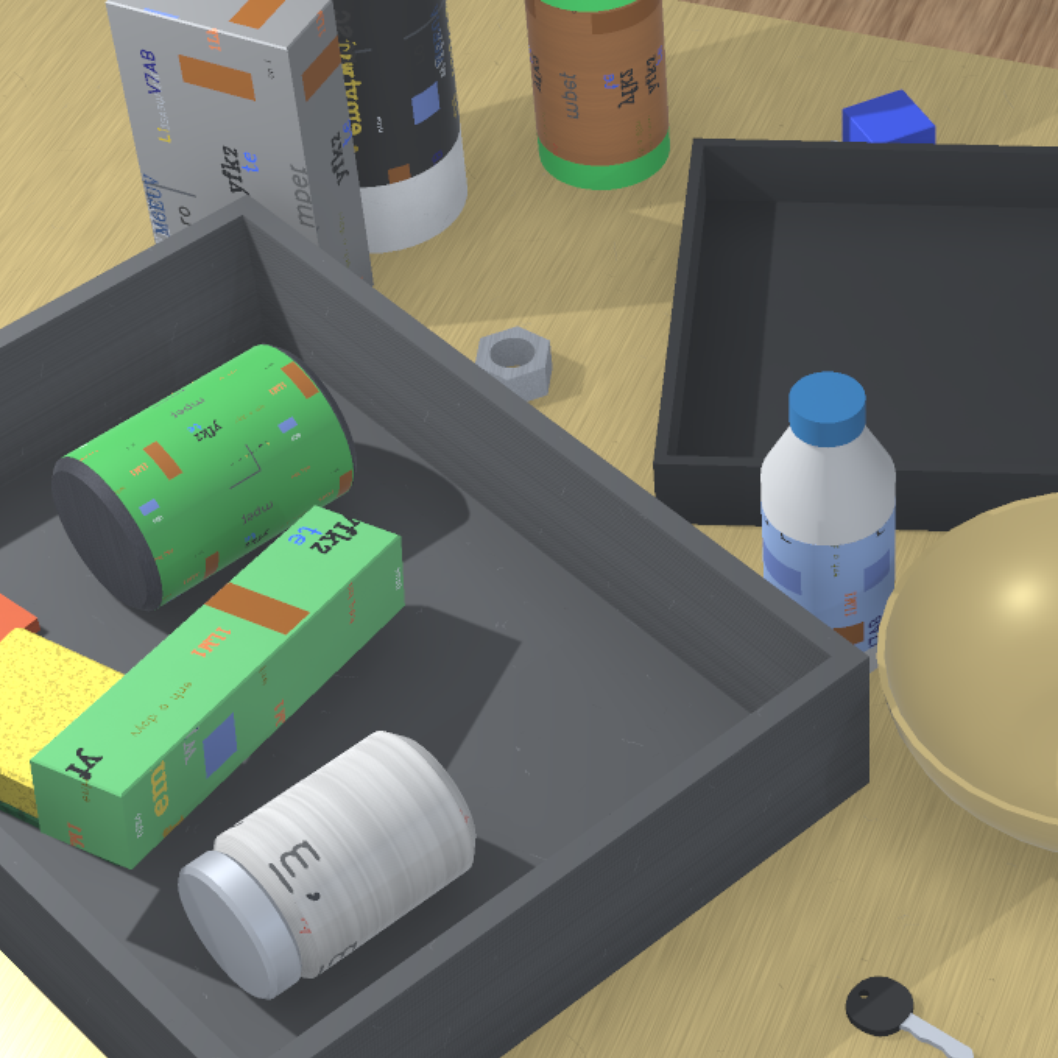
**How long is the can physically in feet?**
around 0.4 feet

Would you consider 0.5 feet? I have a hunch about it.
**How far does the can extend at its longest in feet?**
around 0.4 feet

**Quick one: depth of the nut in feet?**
around 4.8 feet

